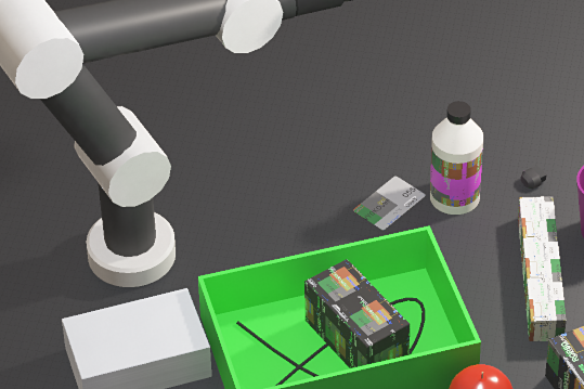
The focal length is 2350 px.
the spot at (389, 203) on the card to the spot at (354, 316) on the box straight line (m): 0.29
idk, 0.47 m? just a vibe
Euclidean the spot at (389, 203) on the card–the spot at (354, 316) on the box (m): 0.29
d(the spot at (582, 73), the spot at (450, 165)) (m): 0.34
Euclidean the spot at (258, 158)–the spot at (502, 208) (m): 0.33
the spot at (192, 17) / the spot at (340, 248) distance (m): 0.35
